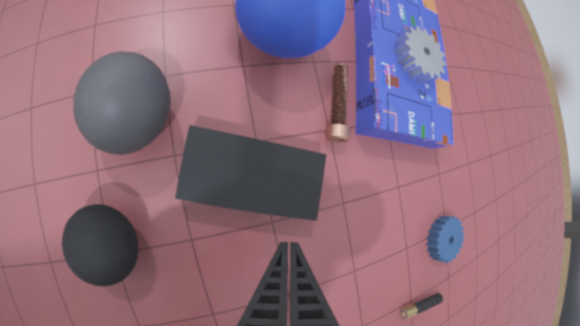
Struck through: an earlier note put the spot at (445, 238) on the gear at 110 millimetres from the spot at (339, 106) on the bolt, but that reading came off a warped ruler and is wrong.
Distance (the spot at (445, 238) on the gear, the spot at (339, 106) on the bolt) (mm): 139
